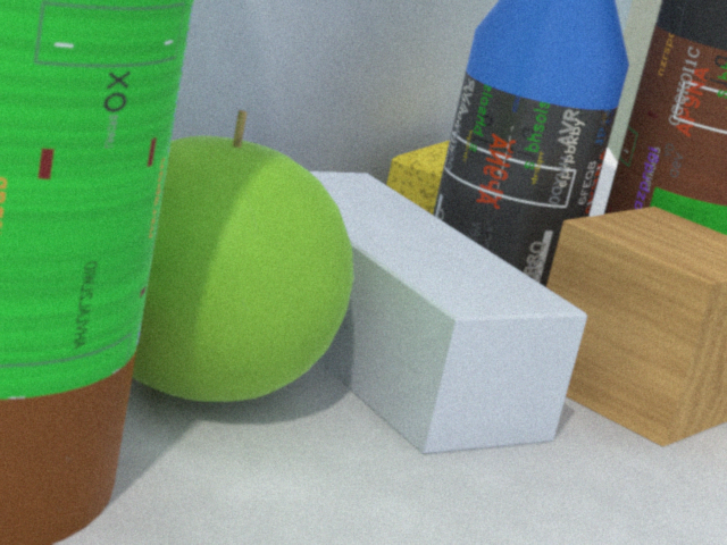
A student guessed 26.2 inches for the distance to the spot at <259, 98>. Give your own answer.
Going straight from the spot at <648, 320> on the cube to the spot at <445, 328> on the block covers 3.2 inches.
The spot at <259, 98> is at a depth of 20.1 inches.
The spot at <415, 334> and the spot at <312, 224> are 1.9 inches apart.
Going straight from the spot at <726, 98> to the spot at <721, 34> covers 0.9 inches.
